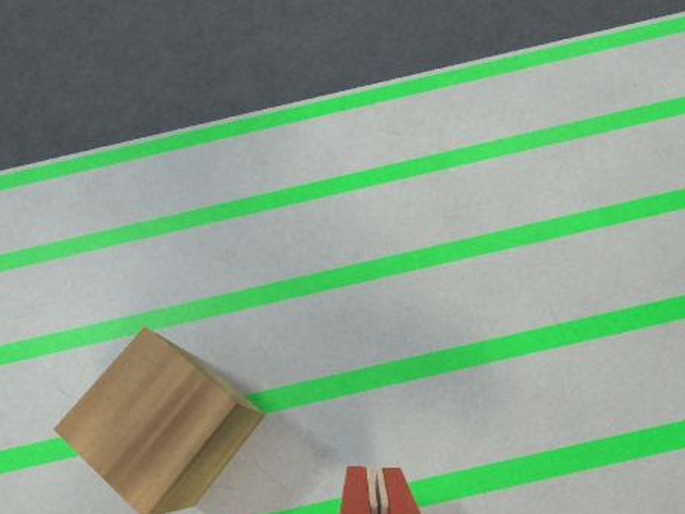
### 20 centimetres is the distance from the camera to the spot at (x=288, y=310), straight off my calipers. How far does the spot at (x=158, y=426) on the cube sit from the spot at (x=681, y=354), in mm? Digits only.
192

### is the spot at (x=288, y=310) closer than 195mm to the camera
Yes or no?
No.

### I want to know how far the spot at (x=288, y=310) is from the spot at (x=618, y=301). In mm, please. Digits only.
134

